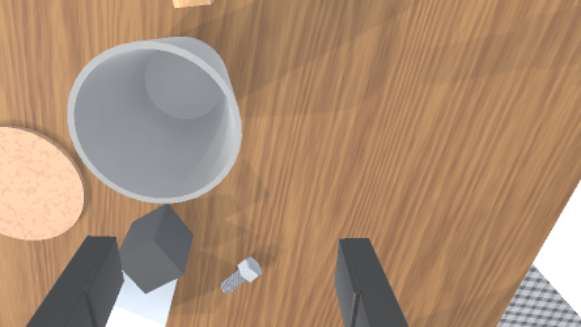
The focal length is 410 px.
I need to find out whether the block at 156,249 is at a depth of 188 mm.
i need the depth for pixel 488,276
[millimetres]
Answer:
338 mm
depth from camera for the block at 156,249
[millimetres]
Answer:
253 mm
